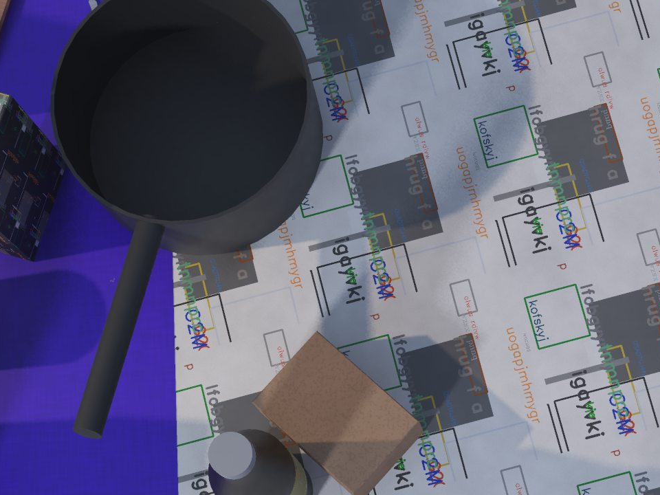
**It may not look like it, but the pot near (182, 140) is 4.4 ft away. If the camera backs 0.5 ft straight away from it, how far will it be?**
That would be 4.9 ft.

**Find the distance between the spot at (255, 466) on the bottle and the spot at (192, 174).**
I get 0.9 ft.

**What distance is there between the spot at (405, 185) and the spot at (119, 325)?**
I get 0.7 ft.

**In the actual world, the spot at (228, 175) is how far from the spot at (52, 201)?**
0.4 ft

